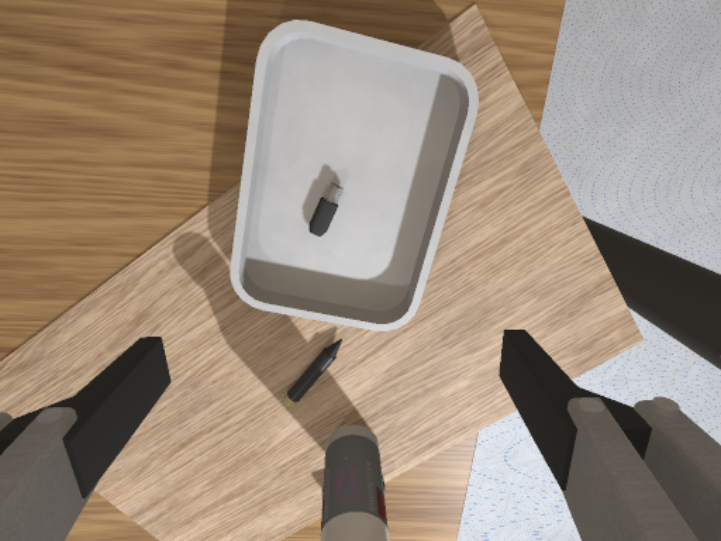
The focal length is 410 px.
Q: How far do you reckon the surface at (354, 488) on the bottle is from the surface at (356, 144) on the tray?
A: Approximately 0.306 metres.
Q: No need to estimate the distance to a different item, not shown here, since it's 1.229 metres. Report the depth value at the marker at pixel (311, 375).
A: Approximately 0.411 metres.
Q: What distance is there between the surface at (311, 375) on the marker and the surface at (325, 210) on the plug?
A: Approximately 0.167 metres.
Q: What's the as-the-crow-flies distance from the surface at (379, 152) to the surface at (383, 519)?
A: Approximately 0.319 metres.
